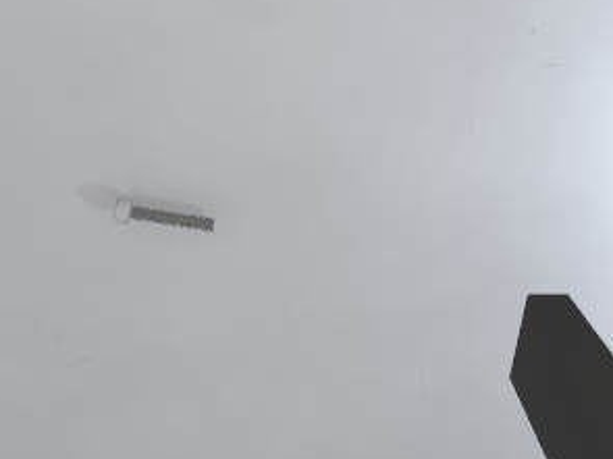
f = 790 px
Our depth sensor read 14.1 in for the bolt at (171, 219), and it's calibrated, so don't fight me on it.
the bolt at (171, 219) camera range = 14.1 in.
